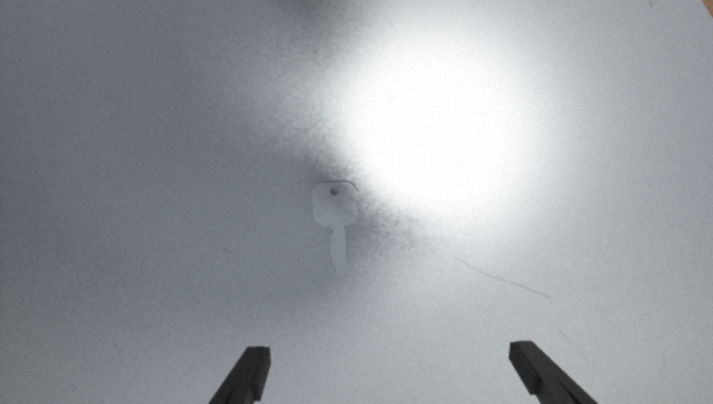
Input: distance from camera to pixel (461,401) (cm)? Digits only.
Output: 22.4
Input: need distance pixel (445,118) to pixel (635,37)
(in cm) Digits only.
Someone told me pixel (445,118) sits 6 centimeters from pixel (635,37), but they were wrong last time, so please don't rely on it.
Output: 8.7
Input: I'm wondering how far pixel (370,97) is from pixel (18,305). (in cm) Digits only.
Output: 21.3
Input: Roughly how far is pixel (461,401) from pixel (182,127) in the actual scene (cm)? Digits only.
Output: 20.3
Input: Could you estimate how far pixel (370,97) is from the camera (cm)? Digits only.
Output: 18.5
